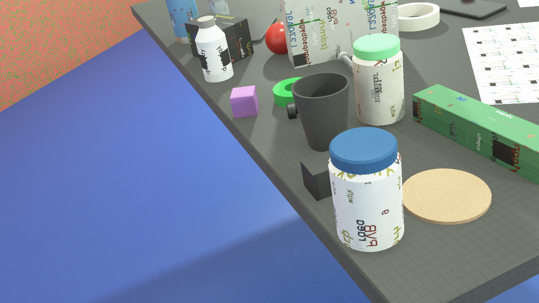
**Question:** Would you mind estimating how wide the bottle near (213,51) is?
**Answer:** About 5.3cm

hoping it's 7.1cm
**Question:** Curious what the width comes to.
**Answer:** About 5.3cm

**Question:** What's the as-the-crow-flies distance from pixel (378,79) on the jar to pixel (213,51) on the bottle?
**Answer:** About 34.8cm

